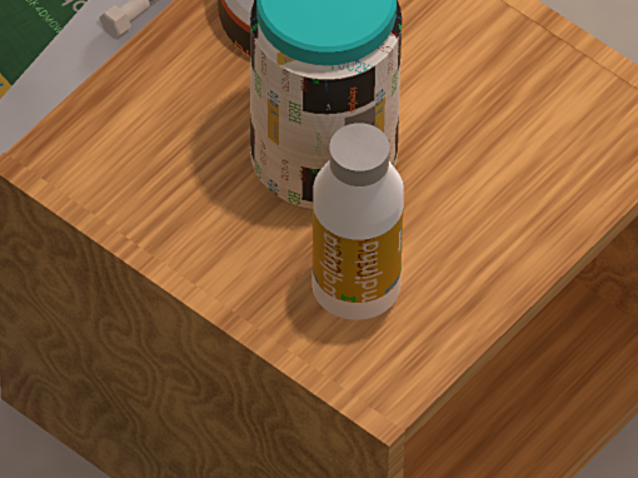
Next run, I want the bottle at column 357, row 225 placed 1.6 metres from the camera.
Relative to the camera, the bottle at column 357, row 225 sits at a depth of 3.1 metres.
